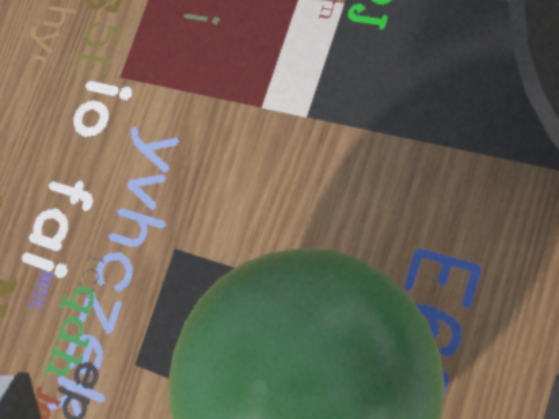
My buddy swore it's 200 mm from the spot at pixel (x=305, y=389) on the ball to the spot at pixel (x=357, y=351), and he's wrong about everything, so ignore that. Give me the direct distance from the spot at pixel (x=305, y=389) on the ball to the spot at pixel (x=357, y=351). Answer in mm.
Estimated: 11 mm.
